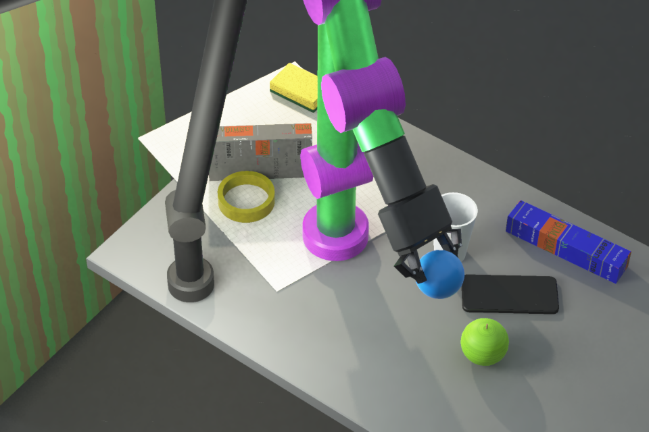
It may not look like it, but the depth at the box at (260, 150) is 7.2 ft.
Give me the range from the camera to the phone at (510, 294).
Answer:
Depth: 6.9 ft.
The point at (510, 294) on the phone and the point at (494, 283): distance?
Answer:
0.1 ft
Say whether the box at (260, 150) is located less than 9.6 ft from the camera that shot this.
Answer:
Yep.
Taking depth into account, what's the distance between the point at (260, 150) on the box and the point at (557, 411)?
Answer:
I get 1.8 ft.
